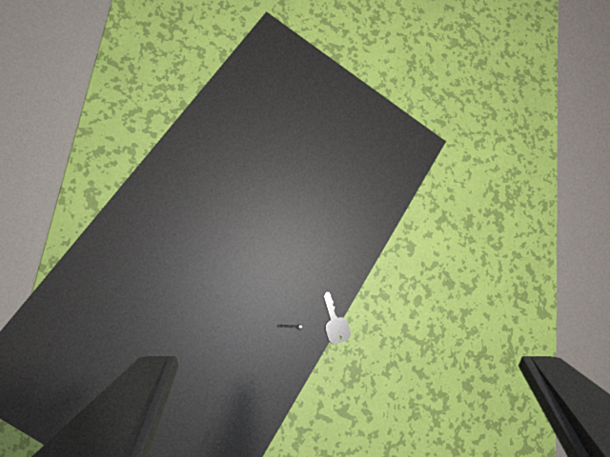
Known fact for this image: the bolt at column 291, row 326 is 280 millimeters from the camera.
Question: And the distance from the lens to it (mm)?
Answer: 280 millimeters

